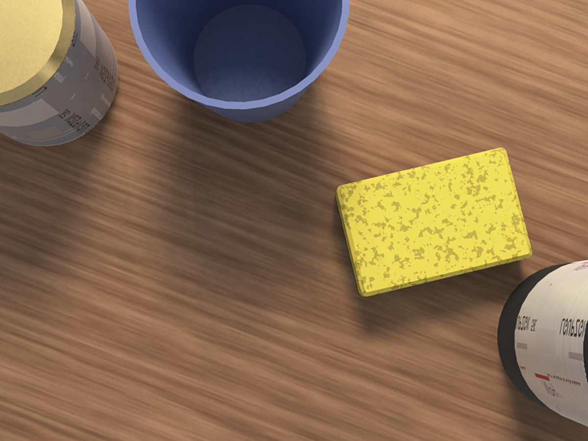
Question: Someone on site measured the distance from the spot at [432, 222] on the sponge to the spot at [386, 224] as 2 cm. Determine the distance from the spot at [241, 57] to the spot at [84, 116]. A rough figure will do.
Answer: approx. 8 cm

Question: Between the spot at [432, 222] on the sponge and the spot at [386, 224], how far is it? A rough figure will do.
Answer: 2 cm

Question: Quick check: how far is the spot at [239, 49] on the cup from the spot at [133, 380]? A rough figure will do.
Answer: approx. 16 cm

